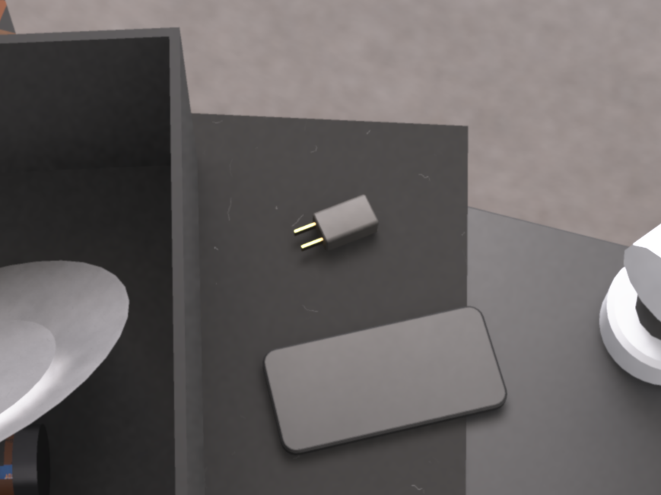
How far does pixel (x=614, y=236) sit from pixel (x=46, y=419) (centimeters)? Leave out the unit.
87
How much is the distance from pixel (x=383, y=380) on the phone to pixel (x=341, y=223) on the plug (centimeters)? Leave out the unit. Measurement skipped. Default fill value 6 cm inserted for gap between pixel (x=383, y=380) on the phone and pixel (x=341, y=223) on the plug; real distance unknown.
11
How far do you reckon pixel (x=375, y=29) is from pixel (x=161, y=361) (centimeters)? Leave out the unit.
54
